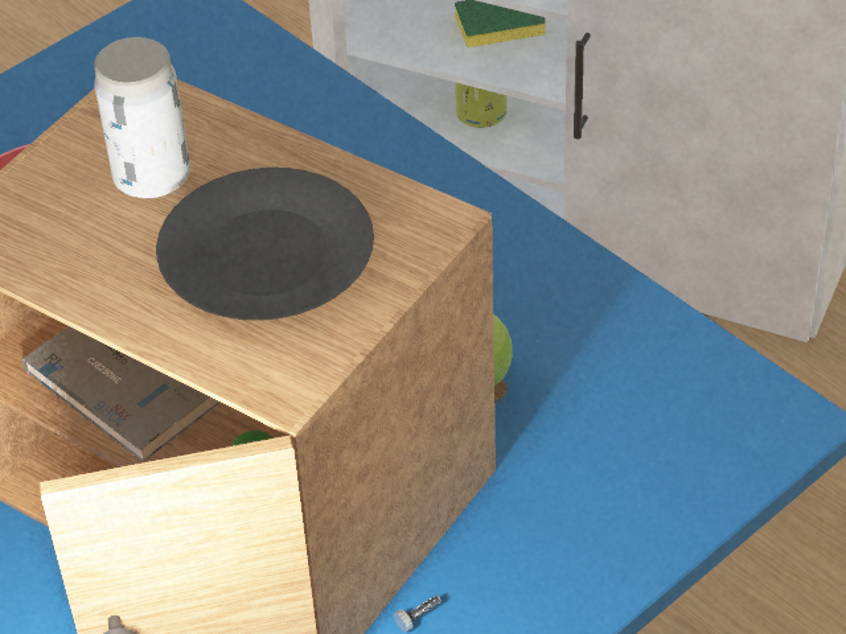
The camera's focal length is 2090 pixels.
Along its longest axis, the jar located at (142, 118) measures 0.4 feet.
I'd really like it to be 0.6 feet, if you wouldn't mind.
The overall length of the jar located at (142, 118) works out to 0.4 feet.
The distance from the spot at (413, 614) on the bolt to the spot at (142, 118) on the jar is 1.6 feet.
